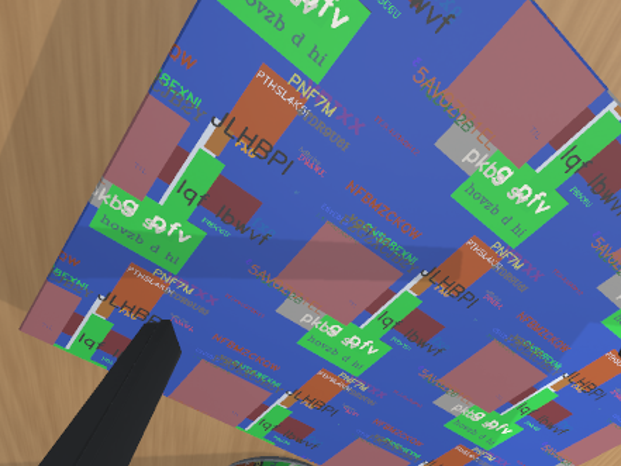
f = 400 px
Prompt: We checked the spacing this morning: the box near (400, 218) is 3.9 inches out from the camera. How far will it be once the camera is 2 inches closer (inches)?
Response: 1.9 inches

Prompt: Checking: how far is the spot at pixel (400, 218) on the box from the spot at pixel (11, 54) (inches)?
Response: 4.3 inches

